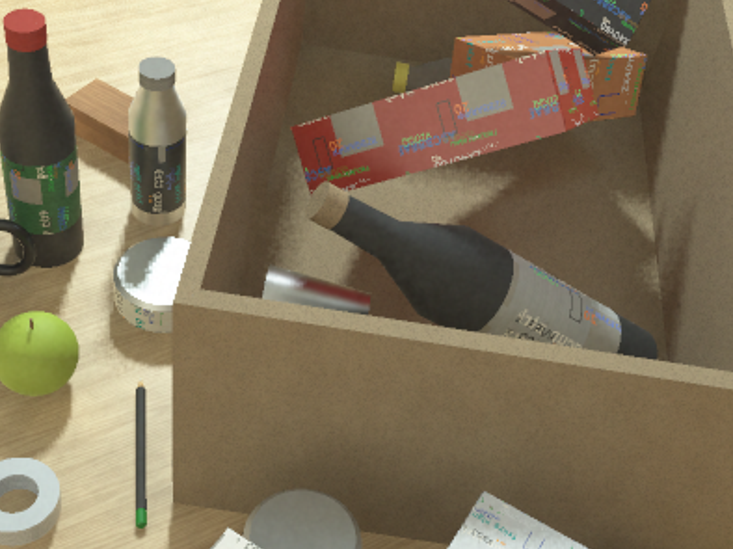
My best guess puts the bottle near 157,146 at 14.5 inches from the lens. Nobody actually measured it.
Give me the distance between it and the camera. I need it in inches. ~38.1 inches
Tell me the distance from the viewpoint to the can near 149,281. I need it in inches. ~37 inches
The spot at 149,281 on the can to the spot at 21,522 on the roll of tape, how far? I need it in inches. ~9 inches
